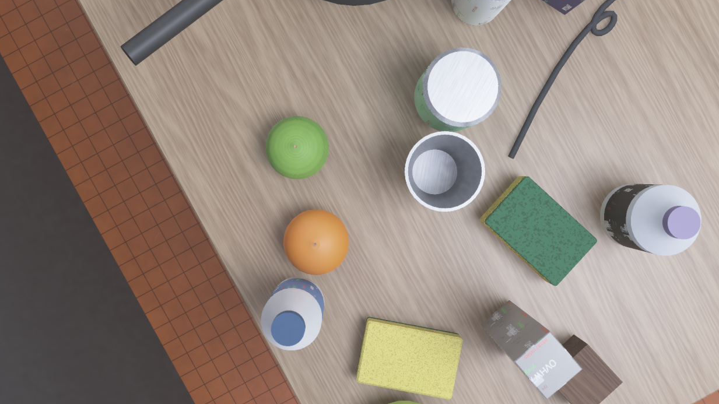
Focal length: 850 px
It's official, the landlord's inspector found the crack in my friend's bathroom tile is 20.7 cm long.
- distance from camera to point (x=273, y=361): 164.8 cm.
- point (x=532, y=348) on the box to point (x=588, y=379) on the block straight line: 16.6 cm.
